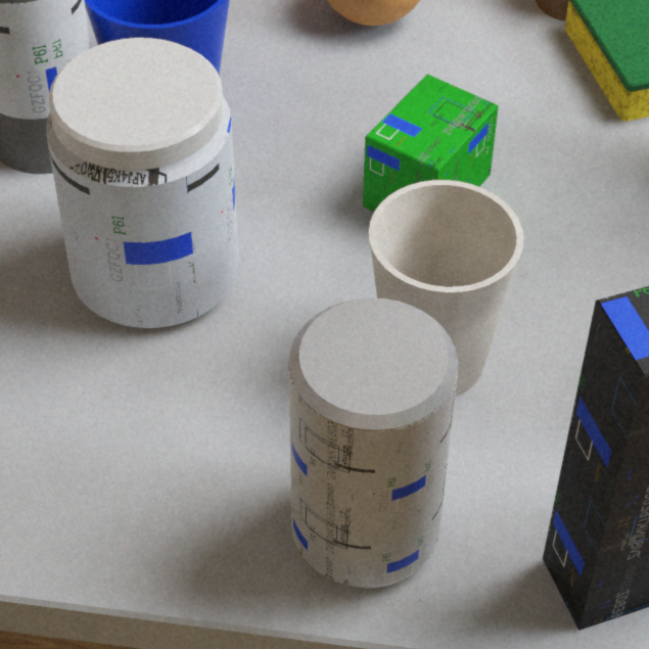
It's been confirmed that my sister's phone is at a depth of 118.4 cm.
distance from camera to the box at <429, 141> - 77.8 cm
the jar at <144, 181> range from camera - 68.3 cm
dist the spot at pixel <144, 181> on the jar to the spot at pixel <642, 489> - 25.8 cm
